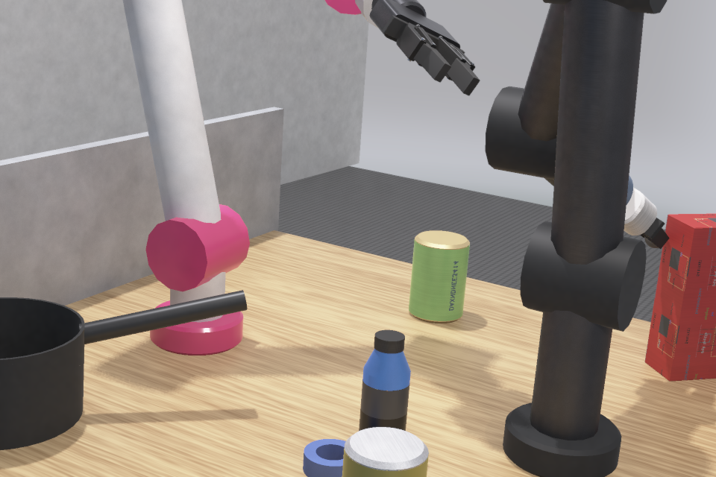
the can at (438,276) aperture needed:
7.1 centimetres
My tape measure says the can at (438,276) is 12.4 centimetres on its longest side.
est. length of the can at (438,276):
12.4 centimetres
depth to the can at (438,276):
141.1 centimetres
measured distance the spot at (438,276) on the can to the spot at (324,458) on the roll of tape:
42 centimetres
